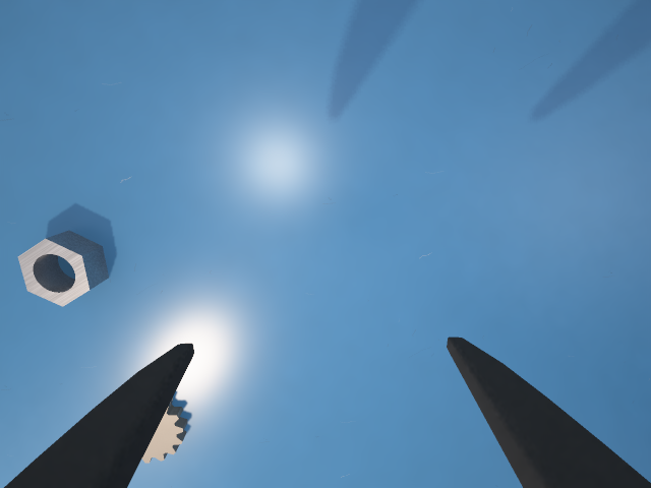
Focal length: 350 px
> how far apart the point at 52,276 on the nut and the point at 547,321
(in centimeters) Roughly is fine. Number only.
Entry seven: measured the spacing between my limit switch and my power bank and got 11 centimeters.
28
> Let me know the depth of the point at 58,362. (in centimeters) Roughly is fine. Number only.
21
